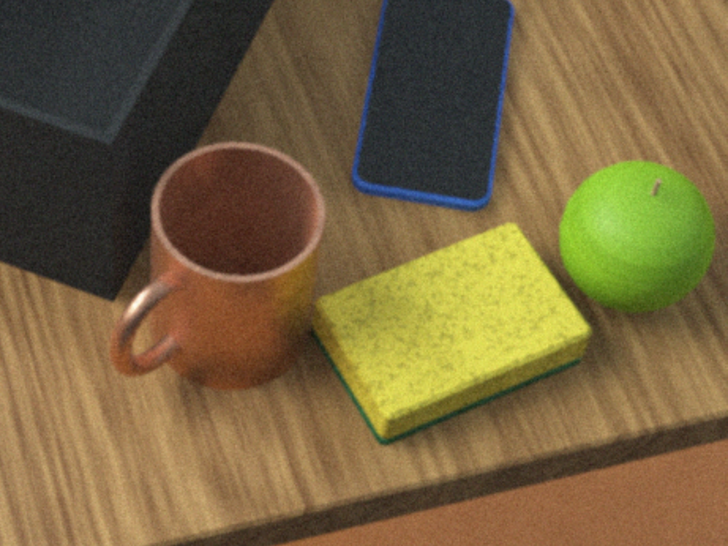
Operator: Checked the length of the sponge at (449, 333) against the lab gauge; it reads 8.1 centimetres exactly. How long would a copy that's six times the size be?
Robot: 48.6 centimetres.
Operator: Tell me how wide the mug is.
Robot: Roughly 5.2 centimetres.
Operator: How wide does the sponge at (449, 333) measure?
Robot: Roughly 5.3 centimetres.
